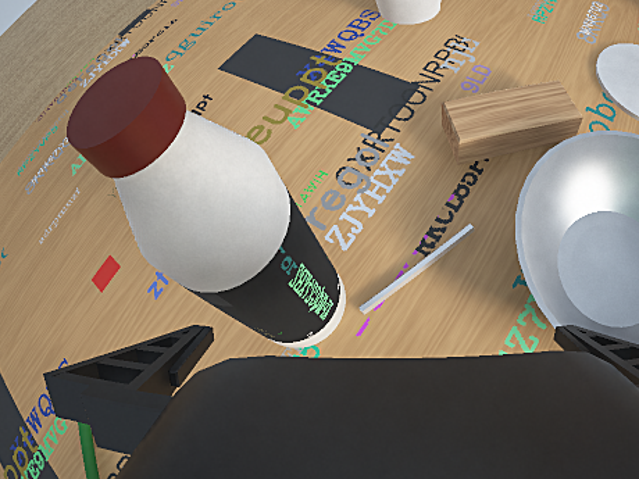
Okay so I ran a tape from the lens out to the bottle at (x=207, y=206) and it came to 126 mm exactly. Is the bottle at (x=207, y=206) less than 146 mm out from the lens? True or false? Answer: true
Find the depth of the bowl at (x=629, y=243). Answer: 216 mm
